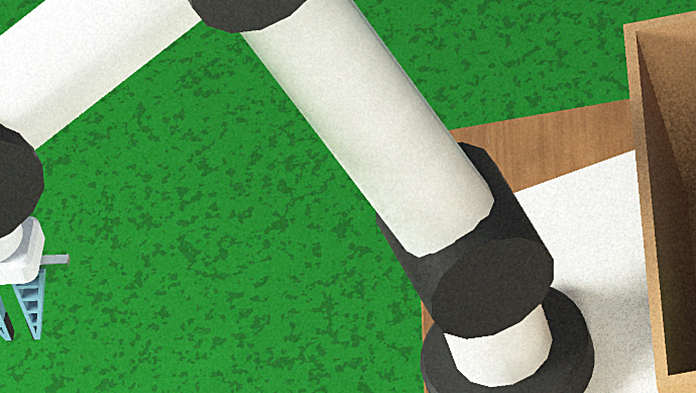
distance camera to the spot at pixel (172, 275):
6.1 m.
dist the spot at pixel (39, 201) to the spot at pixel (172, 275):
0.21 m.
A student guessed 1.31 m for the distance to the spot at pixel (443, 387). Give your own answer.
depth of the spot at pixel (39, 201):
6.22 m.
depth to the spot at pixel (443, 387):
4.65 m.
